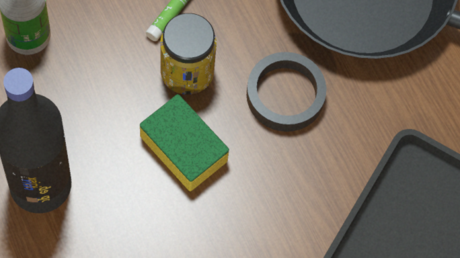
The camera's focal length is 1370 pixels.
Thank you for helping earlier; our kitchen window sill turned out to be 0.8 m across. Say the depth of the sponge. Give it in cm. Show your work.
Physical size ≈ 10.2 cm
Edge pixels: (156, 111), (212, 173)
Apparent size = sqrt((212 - 156)^2 + (173 - 111)^2) = 84 px
Depth = focal length * physical size / apparent size = 1370 * 10.2 / 84 = 166.4 cm
